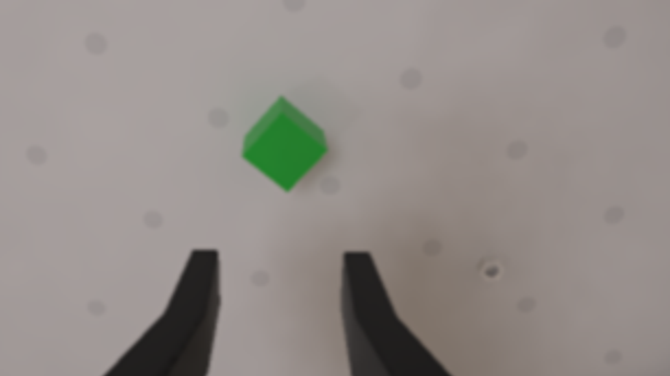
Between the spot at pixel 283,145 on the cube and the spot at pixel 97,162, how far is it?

Somewhere around 8.2 cm.

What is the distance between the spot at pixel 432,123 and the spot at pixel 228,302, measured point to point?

Estimated: 12.1 cm.

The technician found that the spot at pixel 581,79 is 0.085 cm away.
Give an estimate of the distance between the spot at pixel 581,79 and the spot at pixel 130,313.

I'd say 21.7 cm.

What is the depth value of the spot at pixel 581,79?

About 23.7 cm, going by the photo. Is 0.085 cm a typo?

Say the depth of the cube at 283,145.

Depth: 21.1 cm.

